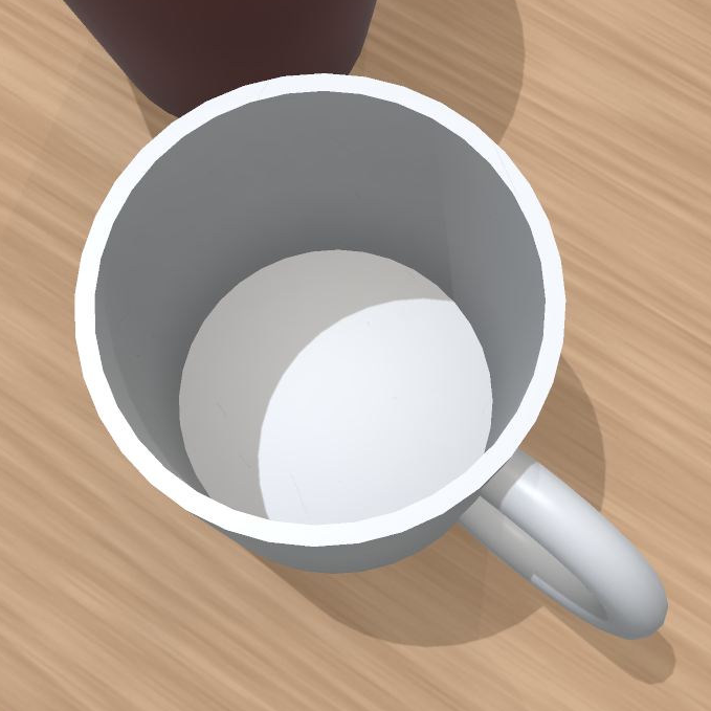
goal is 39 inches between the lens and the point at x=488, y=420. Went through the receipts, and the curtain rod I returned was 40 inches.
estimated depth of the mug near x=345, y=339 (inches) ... 10
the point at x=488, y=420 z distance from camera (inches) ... 10
